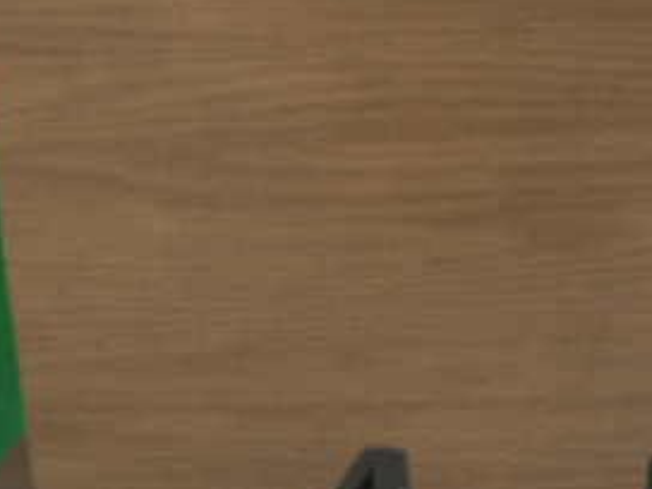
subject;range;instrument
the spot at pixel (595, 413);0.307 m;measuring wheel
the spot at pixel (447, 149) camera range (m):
0.287
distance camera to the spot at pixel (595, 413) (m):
0.307
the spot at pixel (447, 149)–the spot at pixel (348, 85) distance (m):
0.038
